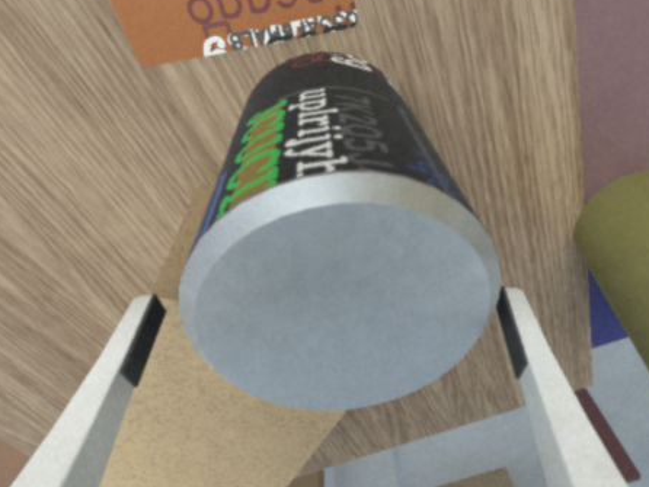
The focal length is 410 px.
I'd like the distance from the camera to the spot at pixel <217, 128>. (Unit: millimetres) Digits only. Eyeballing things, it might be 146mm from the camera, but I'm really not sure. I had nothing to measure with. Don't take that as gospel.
178
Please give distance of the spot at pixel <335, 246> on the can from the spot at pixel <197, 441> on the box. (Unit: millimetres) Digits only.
145
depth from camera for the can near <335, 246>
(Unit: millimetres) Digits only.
80
